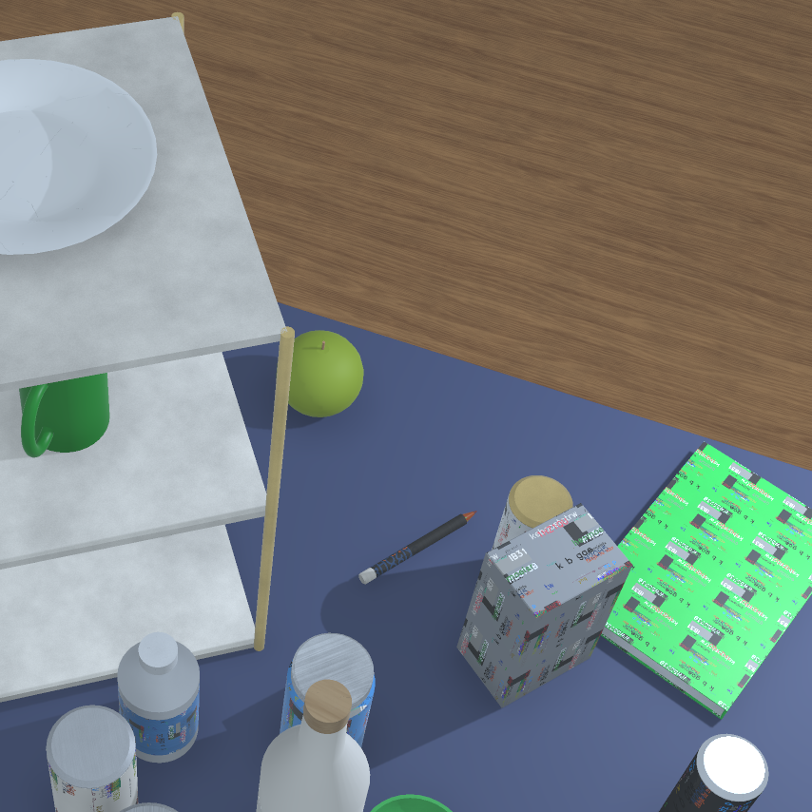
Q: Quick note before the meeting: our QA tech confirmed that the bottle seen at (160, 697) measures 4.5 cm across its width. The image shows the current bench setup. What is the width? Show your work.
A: Real size = 4.5 cm (given)
So the width is 4.5 cm.
